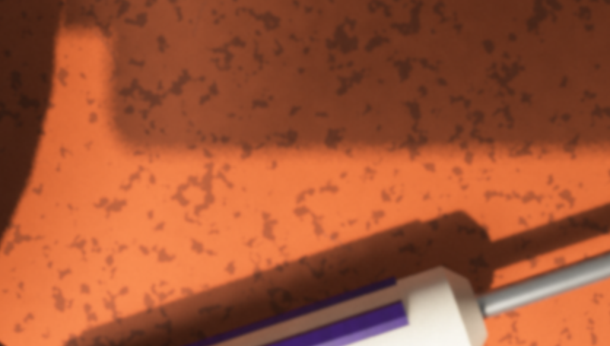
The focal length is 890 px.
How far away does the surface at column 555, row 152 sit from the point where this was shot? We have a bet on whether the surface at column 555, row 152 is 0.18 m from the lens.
0.135 m
